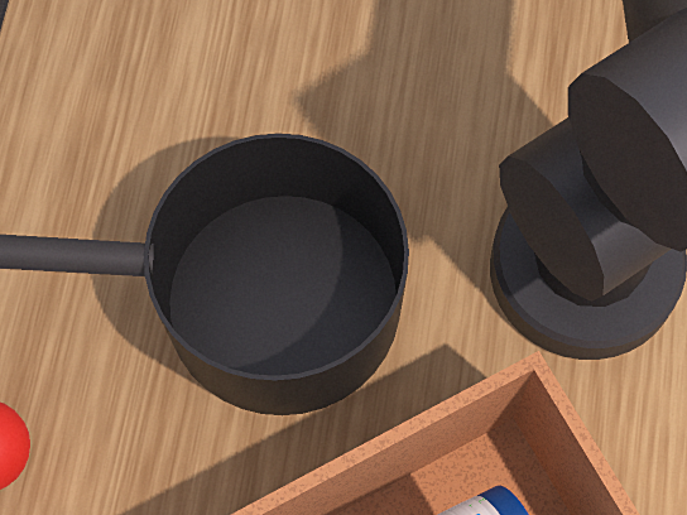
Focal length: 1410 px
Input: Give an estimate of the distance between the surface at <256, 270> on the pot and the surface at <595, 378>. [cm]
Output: Roughly 24.8cm.
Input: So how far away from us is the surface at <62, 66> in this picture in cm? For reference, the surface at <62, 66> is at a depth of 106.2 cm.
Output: 106.2cm.
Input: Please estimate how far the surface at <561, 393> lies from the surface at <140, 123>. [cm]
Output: Roughly 38.9cm.
